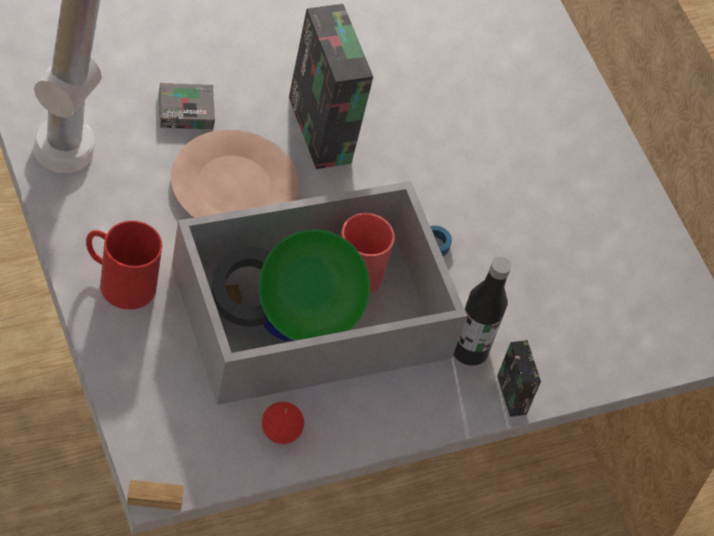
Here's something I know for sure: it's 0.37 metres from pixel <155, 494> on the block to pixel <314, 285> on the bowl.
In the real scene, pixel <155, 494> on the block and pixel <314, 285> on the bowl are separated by 0.37 metres, point to point.
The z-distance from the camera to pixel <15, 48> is 3.04 metres.
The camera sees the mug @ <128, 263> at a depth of 2.84 metres.
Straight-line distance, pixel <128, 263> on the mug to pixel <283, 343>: 0.3 metres.
